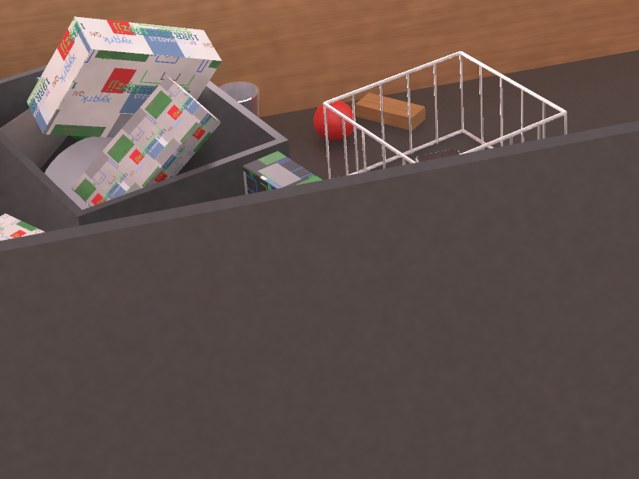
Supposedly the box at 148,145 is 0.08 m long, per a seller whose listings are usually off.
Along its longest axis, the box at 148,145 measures 0.17 m.
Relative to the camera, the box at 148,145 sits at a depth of 2.2 m.
